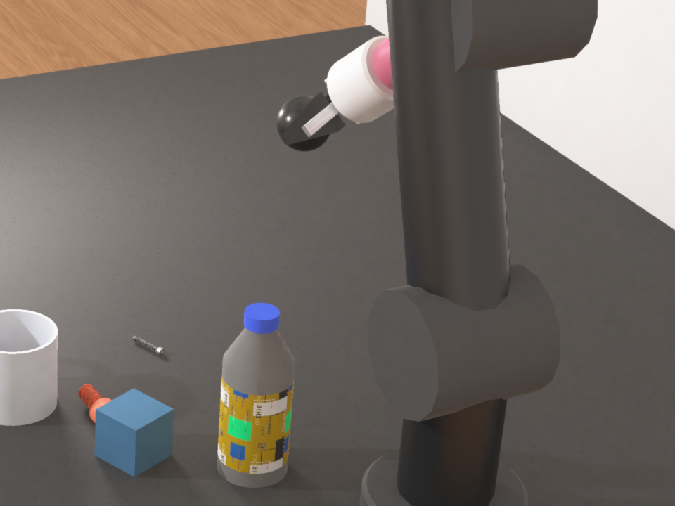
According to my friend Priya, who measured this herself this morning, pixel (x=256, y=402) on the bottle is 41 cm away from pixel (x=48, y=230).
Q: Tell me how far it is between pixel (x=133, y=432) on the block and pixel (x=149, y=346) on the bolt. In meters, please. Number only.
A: 0.17
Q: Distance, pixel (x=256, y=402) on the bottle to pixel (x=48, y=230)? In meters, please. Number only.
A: 0.41
